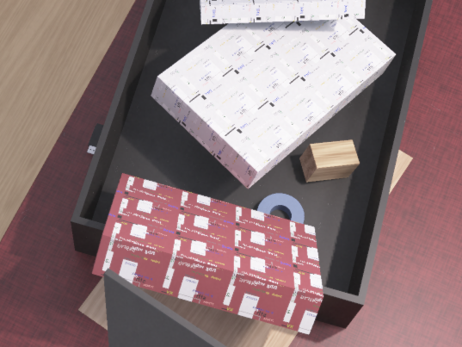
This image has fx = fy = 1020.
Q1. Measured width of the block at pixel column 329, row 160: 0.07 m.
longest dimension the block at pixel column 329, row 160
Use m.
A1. 0.1 m.

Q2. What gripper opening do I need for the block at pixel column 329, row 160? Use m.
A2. Based on your figure, 0.07 m.

